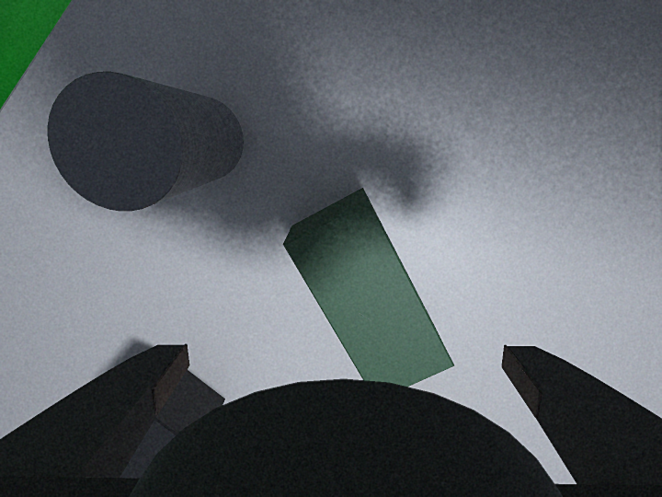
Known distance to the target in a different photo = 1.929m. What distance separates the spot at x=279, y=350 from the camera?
About 0.233m

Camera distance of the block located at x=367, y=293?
About 0.181m

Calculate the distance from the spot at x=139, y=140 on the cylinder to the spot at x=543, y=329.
About 0.219m

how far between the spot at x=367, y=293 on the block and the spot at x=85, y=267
About 0.155m

